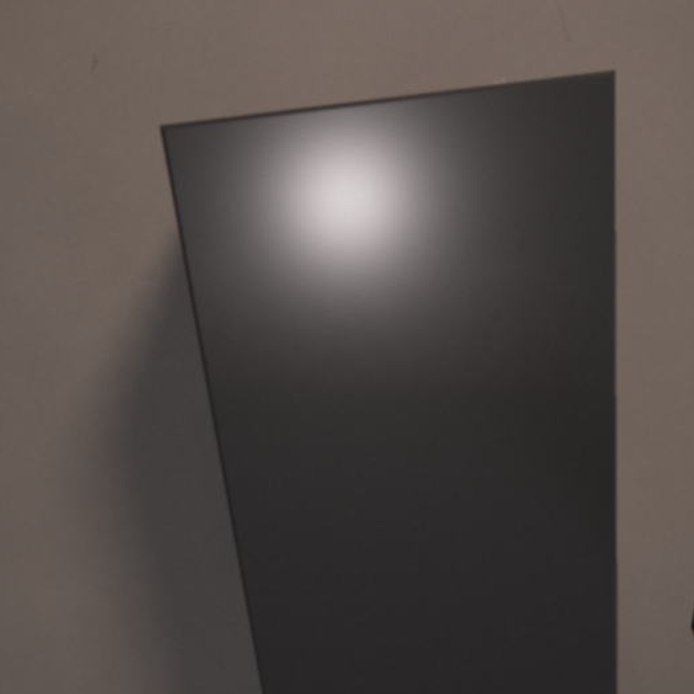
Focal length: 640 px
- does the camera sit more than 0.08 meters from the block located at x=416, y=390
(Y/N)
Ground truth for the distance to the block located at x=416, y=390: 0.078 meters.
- N
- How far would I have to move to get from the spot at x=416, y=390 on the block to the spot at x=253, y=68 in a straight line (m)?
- 0.061 meters
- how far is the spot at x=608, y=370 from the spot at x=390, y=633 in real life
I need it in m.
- 0.045 meters
